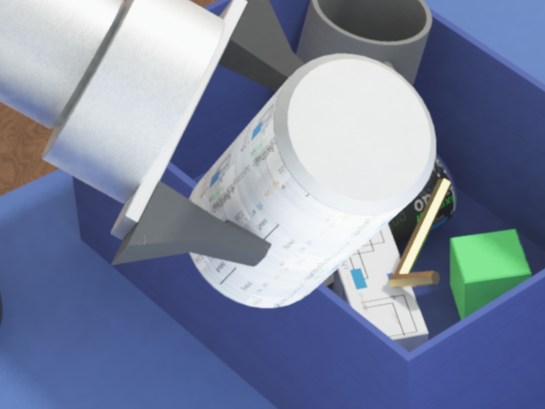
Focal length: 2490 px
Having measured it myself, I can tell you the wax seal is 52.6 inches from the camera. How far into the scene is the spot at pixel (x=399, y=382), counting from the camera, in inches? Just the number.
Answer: 49
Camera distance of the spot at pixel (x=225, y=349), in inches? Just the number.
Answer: 54.9
